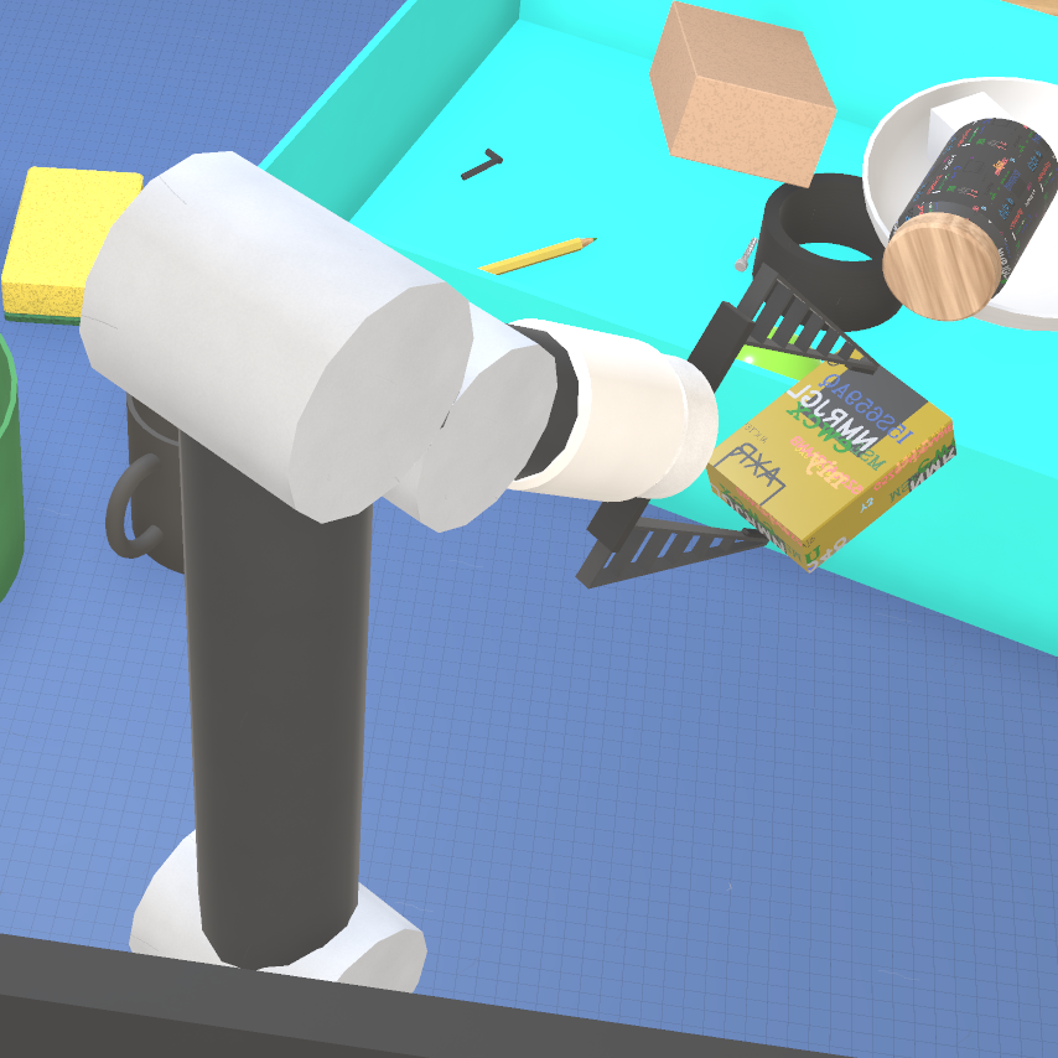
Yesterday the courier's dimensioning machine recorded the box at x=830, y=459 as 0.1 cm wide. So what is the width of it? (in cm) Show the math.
0.1 cm can't be right, so I'll go by the picture.
Distance ~ 114.8 cm
Opposite edges: (748, 521), (912, 389)
Size in pixels = sqrt((912 - 748)**2 + (521 - 389)**2) = 211 px
Focal length ~ 2470 px
Physical size = distance * size in pixels / focal length = 114.8 * 211 / 2470 = 9.8 cm
